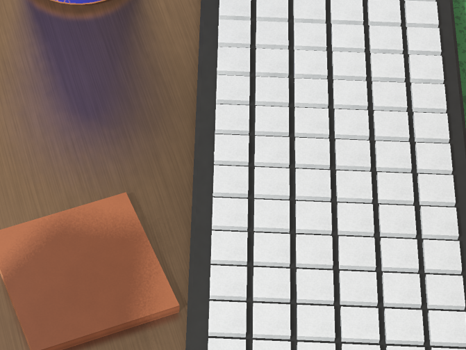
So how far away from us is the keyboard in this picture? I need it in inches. Roughly 24.1in.
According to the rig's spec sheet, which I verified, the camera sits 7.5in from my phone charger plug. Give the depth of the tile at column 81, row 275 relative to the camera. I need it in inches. Roughly 24.8in.
